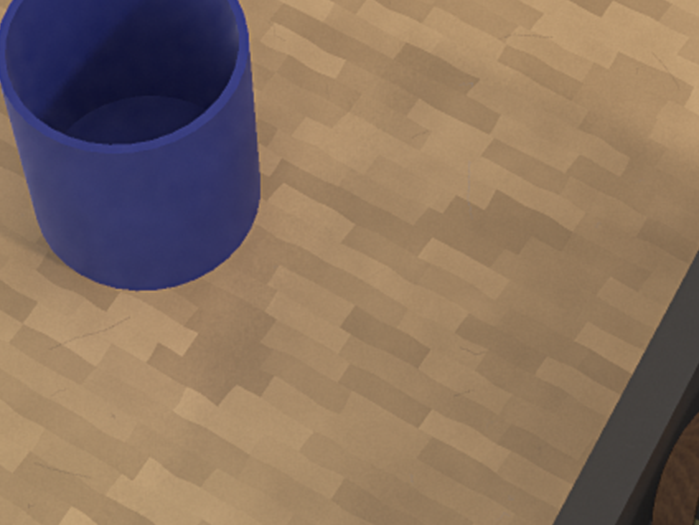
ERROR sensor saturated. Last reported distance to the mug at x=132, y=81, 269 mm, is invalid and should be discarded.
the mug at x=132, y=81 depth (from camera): 738 mm
